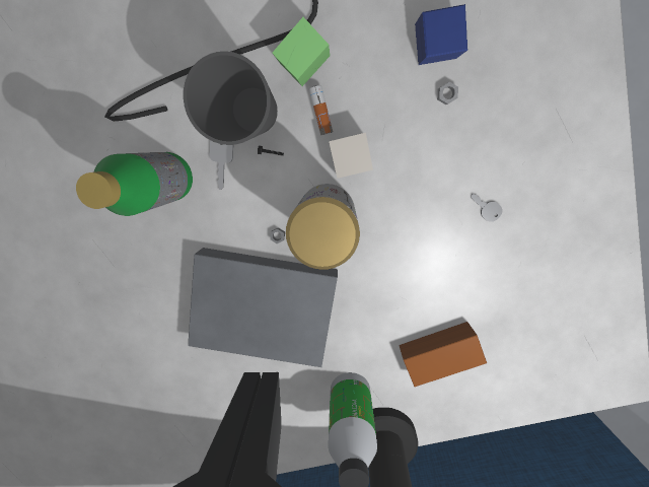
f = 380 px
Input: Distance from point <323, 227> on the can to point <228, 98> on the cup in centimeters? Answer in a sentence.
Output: The vector from point <228, 98> on the cup to point <323, 227> on the can has a length of 18.8 cm.
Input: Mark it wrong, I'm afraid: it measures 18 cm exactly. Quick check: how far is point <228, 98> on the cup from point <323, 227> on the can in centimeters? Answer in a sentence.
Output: Measured in 3D, the distance from point <228, 98> on the cup to point <323, 227> on the can is 18 cm.
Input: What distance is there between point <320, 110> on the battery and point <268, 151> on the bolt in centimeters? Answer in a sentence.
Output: In the real scene, point <320, 110> on the battery and point <268, 151> on the bolt are separated by 7.2 cm, point to point.
